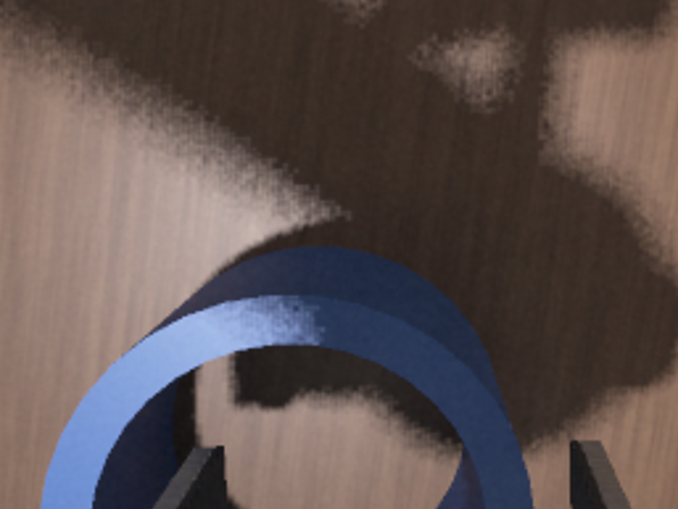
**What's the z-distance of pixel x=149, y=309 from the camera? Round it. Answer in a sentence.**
The camera sees pixel x=149, y=309 at a depth of 19 centimetres.

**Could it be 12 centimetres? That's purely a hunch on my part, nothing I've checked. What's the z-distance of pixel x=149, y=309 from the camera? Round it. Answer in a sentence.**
Seen from the camera, pixel x=149, y=309 lies at a depth of 19 centimetres.

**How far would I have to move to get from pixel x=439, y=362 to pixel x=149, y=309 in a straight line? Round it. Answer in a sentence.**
Measured point to point, pixel x=439, y=362 and pixel x=149, y=309 are 9 centimetres apart.

